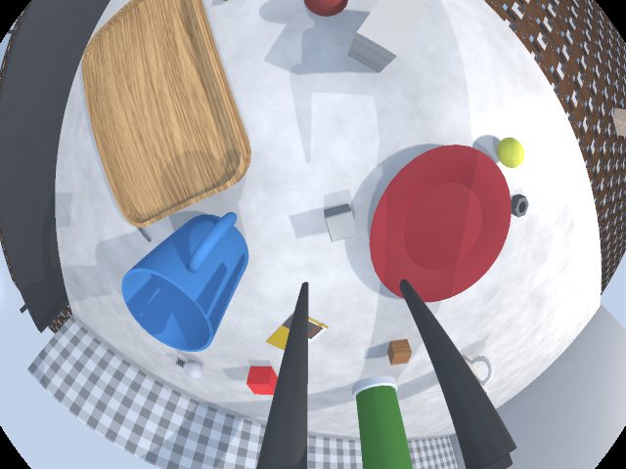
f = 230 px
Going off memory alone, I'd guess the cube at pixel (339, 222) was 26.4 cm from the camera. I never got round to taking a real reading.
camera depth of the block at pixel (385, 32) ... 11.4 cm
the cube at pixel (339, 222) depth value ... 20.6 cm
